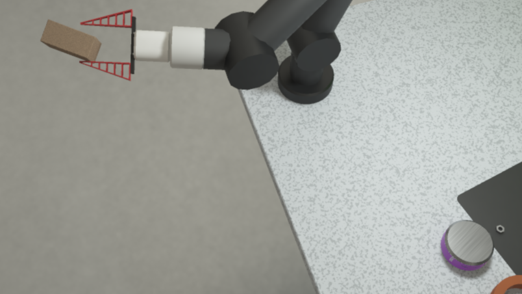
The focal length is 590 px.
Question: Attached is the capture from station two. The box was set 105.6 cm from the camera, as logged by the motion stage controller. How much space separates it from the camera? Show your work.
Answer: Depth ≈ 105.6 cm (given)
Answer: 105.6 cm
